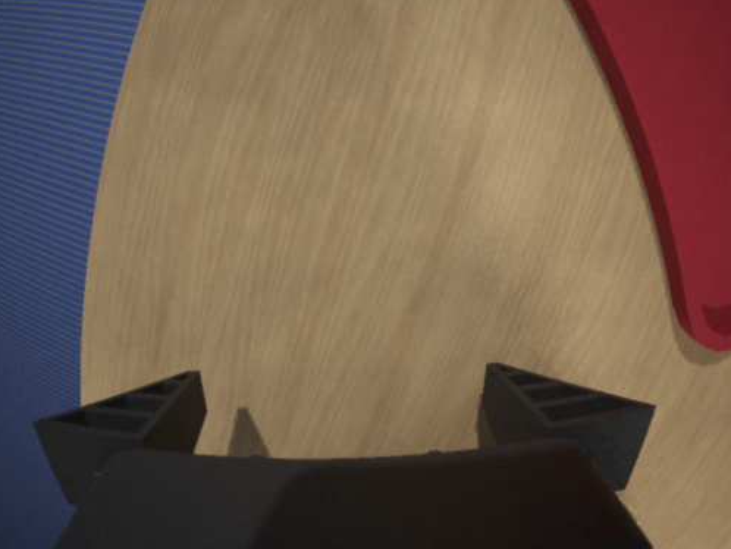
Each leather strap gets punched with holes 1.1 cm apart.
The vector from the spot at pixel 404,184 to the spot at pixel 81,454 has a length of 11.9 cm.
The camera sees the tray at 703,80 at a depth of 12 cm.
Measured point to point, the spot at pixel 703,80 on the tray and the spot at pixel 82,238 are 125.9 cm apart.
